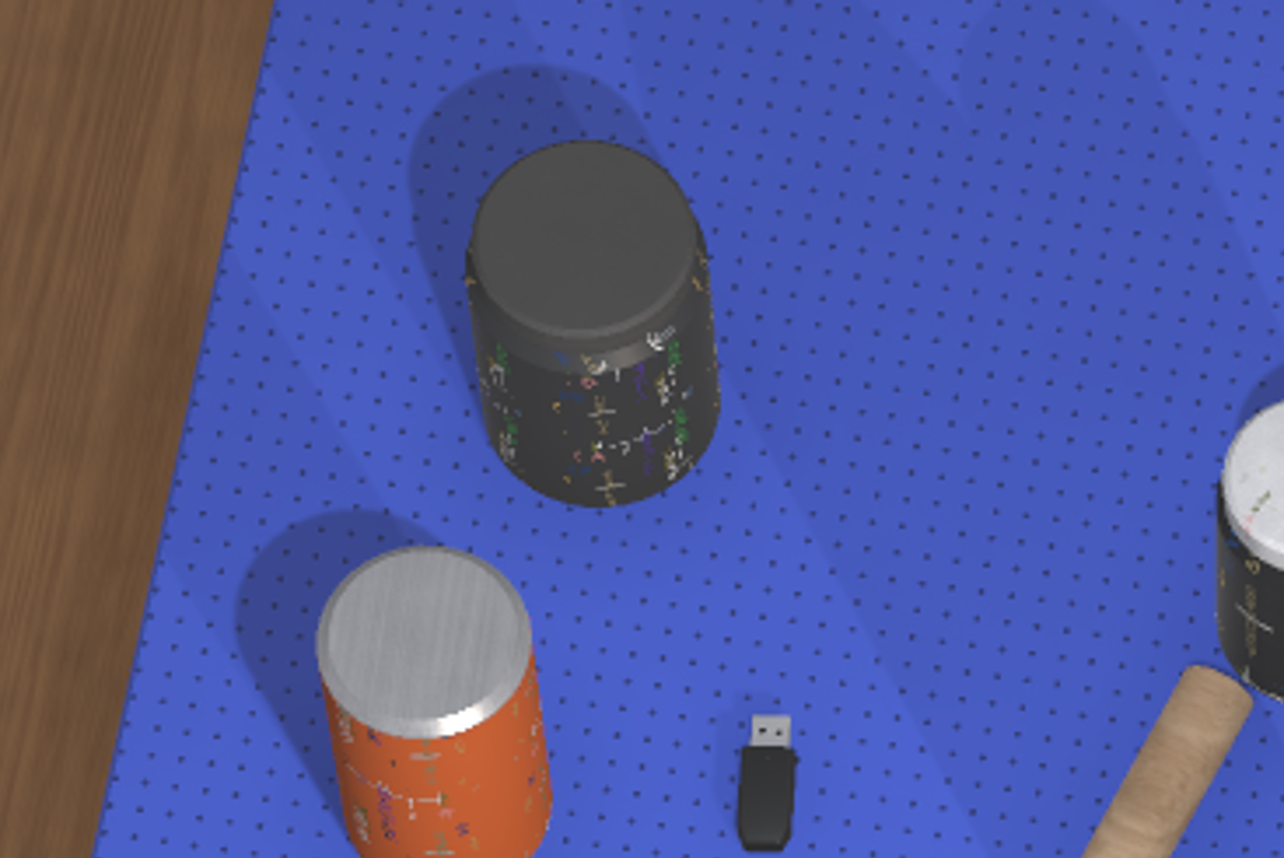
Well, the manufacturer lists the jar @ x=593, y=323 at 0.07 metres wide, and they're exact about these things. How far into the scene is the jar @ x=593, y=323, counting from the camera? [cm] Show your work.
True size = 7.0 cm (from the question)
Edges: (474, 335), (711, 312)
Apparent size = sqrt((711 - 474)**2 + (335 - 312)**2) = 238 px
Focal length ~ 11470 px
Depth = focal length * true size / apparent size = 11470 * 7.0 / 238 = 337.4 cm
